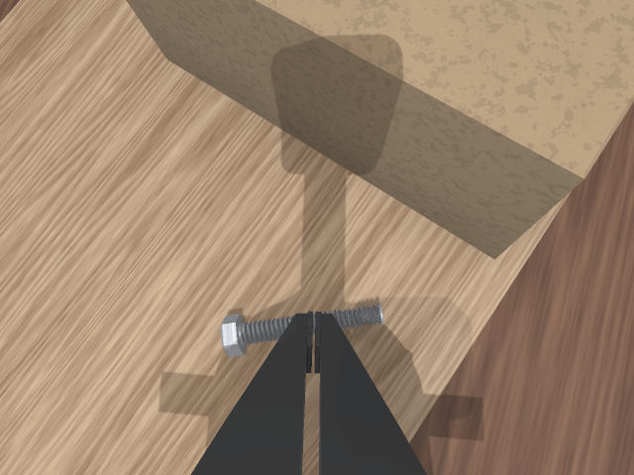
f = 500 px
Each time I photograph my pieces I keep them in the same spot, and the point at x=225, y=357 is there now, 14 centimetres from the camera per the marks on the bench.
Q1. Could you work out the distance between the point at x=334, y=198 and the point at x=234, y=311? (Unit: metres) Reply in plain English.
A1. Straight line: 0.044m.

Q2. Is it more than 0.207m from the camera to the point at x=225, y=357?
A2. no

